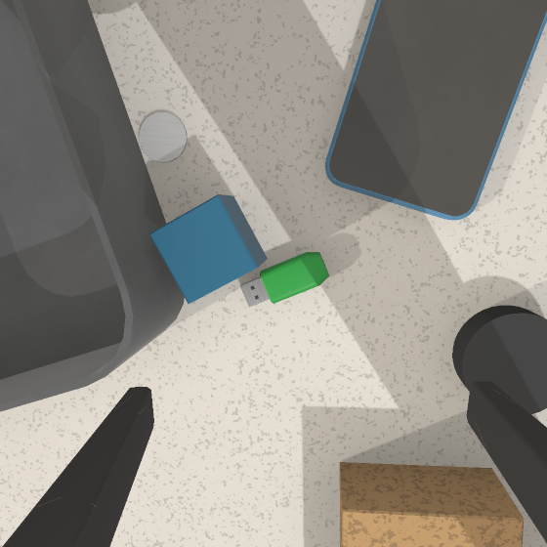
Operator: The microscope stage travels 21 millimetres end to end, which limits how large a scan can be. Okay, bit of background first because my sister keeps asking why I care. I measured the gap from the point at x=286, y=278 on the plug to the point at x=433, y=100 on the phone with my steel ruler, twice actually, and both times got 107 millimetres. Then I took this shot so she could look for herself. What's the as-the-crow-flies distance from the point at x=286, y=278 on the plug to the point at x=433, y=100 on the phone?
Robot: 107 millimetres
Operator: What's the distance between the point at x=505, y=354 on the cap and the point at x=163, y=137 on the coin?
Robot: 196 millimetres
